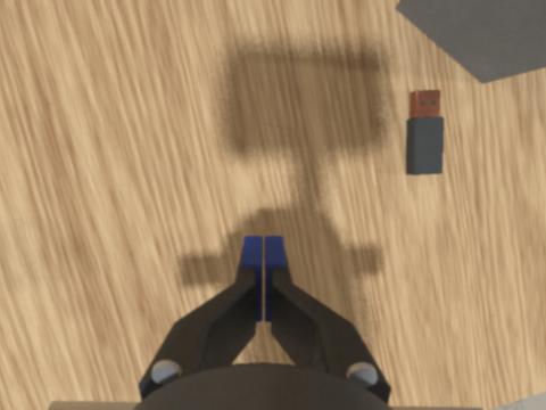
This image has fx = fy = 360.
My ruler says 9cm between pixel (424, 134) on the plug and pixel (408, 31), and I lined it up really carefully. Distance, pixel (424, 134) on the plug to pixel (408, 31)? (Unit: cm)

9

